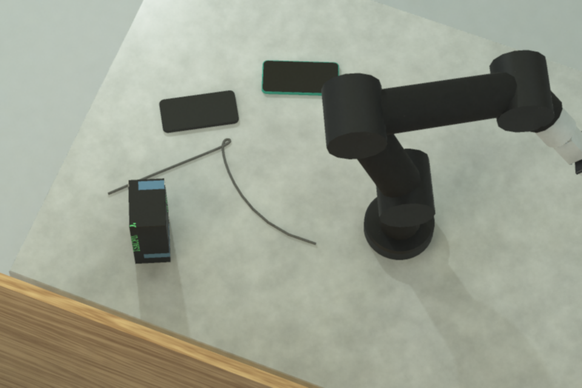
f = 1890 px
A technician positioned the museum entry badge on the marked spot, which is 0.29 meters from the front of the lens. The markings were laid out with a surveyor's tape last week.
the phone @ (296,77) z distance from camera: 3.63 meters
